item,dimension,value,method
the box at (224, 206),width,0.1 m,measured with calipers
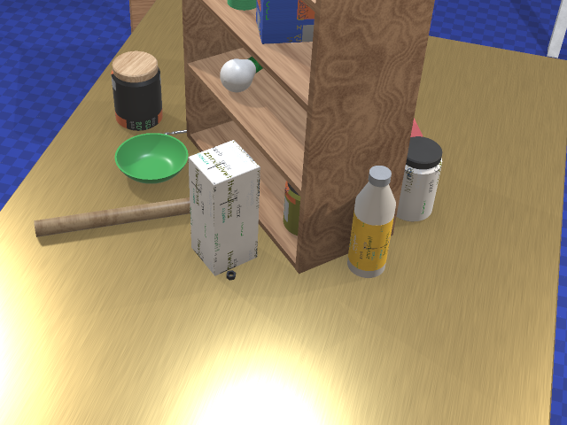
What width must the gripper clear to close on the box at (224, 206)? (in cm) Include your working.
Physical size ≈ 10.0 cm (as stated)
So the width is 10.0 cm.
